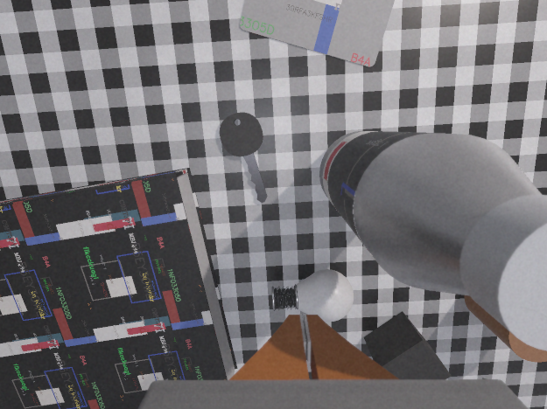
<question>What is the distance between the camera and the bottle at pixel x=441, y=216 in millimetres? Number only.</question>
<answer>81</answer>
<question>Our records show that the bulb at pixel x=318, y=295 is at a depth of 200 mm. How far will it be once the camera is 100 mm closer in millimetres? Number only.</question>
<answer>100</answer>
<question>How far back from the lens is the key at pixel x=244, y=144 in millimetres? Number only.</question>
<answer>204</answer>
